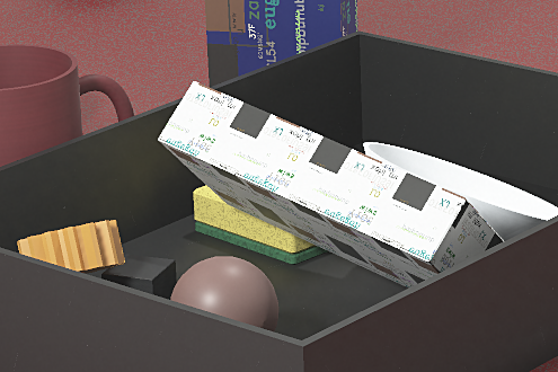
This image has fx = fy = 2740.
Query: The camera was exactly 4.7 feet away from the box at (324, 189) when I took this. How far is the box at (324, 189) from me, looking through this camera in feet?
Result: 4.7
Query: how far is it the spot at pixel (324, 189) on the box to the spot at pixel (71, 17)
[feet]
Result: 2.1
